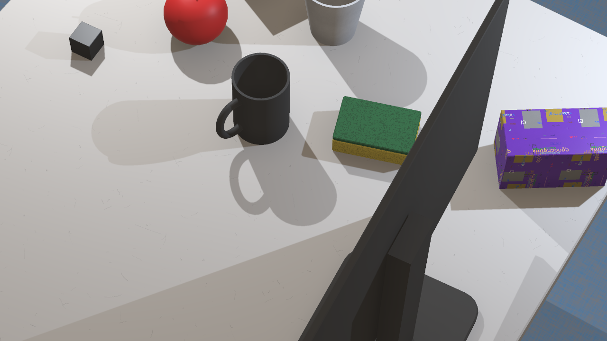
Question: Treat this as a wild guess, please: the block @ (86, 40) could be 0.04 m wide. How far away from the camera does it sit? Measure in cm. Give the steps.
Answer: Actual size ≈ 4.2 cm
Endpoints: (72, 34), (101, 47)
Size in the image = √((101 − 72)² + (47 − 34)²) = 32 px
Focal length ≈ 1490 px
Distance = focal length × actual size / size in the image = 1490 × 4.2 / 32 = 195.6 cm
